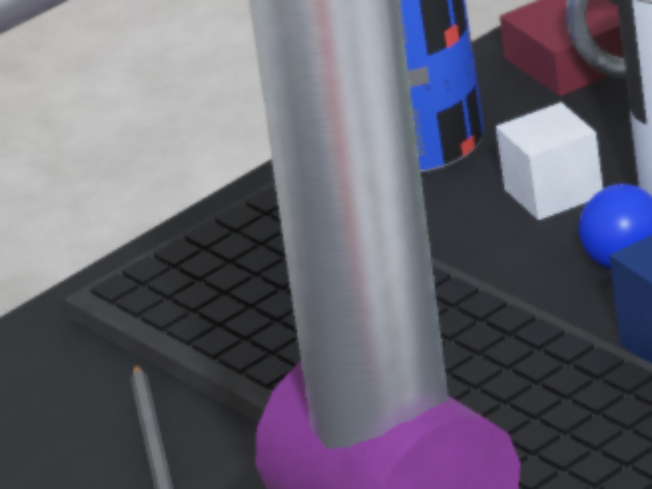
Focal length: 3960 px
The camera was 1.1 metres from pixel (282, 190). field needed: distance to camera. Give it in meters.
1.1 metres
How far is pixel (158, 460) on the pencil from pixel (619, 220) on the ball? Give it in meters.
about 0.18 metres
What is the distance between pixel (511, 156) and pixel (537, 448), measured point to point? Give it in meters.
about 0.18 metres
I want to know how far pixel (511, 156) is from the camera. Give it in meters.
about 1.43 metres
